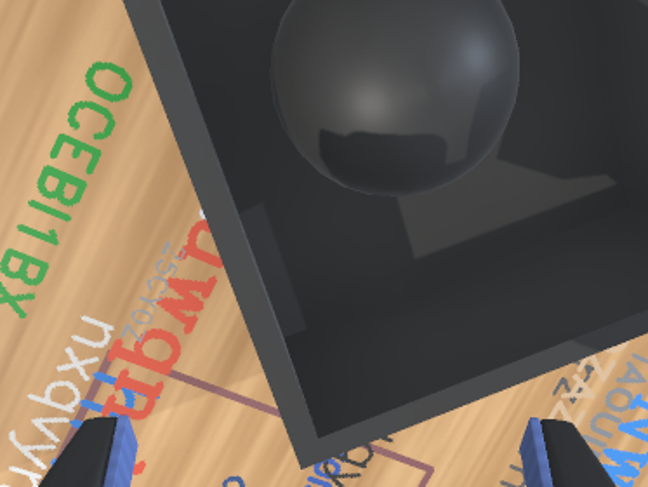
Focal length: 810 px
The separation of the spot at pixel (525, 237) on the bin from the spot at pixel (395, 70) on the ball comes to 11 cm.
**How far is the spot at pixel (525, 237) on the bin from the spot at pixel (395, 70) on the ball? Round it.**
11 cm

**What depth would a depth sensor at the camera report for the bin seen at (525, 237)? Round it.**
27 cm from the camera.

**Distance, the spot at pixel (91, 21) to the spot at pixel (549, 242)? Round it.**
Straight line: 16 cm.

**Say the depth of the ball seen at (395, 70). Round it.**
The camera is 18 cm from the ball seen at (395, 70).

